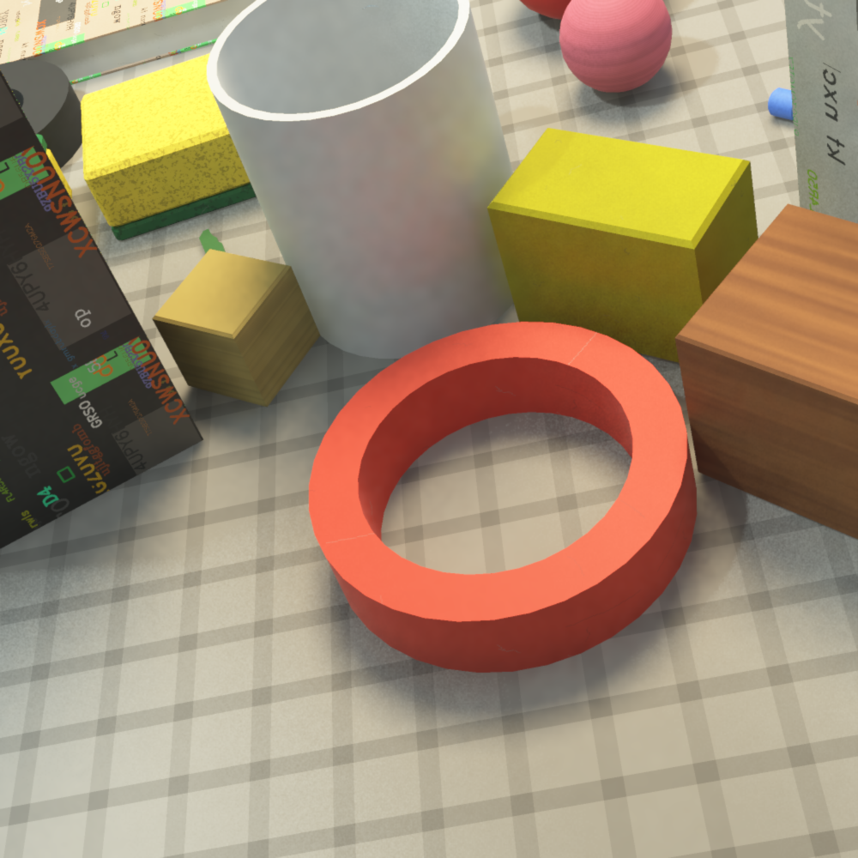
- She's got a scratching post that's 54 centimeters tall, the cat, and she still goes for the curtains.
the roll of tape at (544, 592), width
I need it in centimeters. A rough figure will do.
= 10
